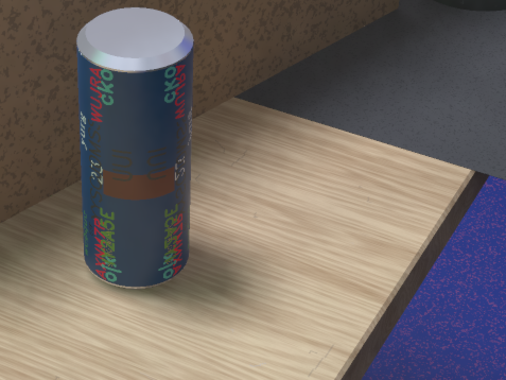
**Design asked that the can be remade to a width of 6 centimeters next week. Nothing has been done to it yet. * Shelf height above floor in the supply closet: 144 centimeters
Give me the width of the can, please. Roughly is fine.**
5 centimeters or so.

